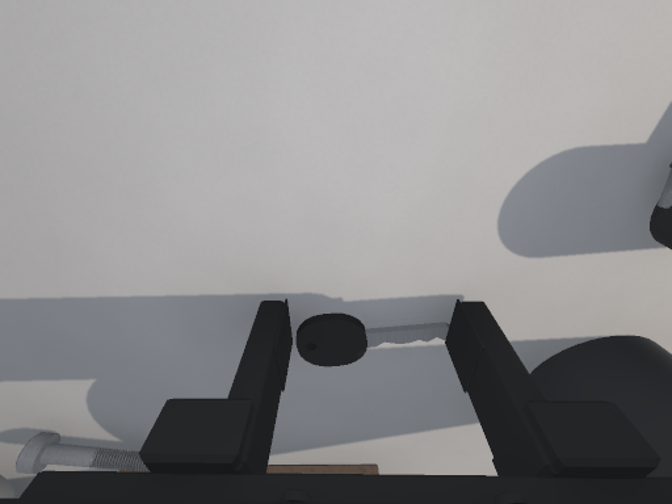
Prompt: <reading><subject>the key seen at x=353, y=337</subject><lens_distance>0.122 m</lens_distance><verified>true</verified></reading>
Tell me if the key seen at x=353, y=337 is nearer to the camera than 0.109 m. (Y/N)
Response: N

